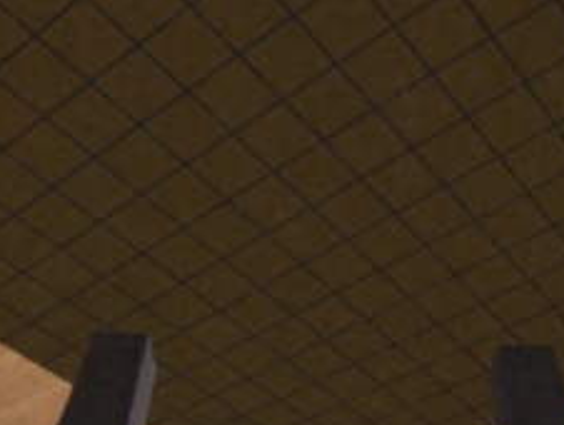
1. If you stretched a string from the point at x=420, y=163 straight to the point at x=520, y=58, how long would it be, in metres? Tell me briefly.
About 0.062 meters apart.
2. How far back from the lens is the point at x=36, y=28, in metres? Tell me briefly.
0.267 meters from the camera.
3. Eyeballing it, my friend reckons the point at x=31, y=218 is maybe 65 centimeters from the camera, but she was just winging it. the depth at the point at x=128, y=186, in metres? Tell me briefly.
Roughly 0.32 meters.
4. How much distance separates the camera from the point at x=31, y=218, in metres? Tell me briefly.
The point at x=31, y=218 sits about 0.334 meters away.
